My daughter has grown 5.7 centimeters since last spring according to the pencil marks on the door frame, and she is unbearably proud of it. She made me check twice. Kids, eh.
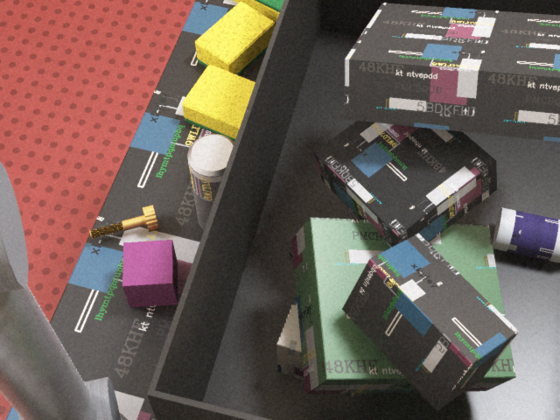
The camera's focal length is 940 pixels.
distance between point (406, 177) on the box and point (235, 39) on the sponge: 38 centimeters
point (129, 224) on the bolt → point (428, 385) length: 41.7 centimeters
